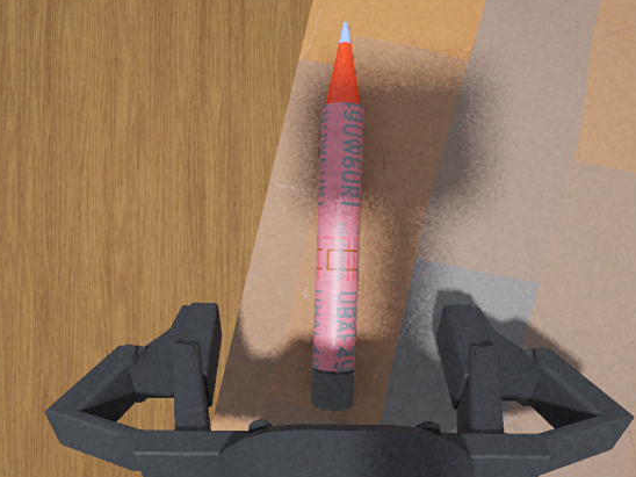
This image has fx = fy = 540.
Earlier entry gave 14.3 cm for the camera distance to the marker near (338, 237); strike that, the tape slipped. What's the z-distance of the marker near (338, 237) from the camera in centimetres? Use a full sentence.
The distance between the lens and the marker near (338, 237) is 17.1 cm.
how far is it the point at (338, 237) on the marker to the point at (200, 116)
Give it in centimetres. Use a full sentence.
As the crow flies, the point at (338, 237) on the marker to the point at (200, 116) is 84.8 cm.
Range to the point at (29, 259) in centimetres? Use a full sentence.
Along the camera's viewing axis, the point at (29, 259) is 97.9 cm out.
